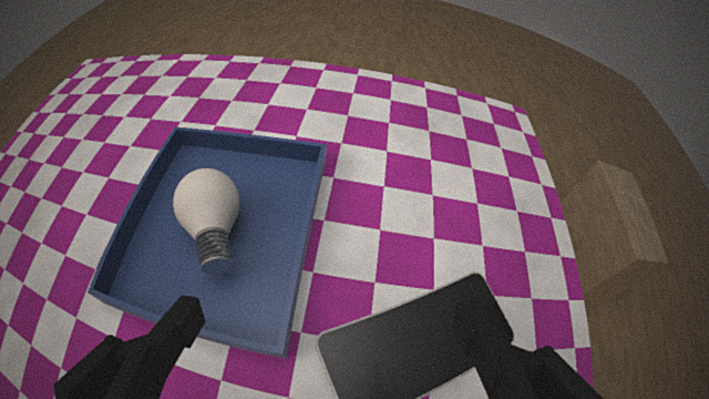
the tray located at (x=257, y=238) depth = 9.8 inches
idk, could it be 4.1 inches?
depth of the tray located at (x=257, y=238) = 9.8 inches
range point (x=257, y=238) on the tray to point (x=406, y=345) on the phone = 5.8 inches
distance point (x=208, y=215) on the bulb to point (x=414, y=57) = 90.5 inches
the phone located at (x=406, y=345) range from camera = 8.1 inches
